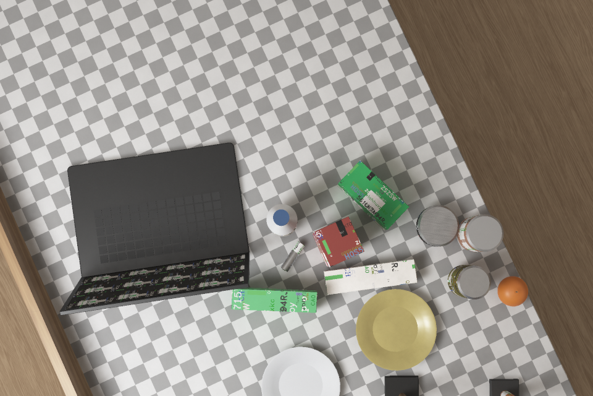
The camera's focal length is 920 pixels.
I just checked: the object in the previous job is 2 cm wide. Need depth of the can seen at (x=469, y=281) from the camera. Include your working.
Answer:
Real size: about 6.3 cm
Edge pixels: (469, 265), (469, 298)
Size in the image = 298 - 265 = 33 px
Depth = focal length * real size / size in the image = 920 * 6.3 / 33 = 175.6 cm
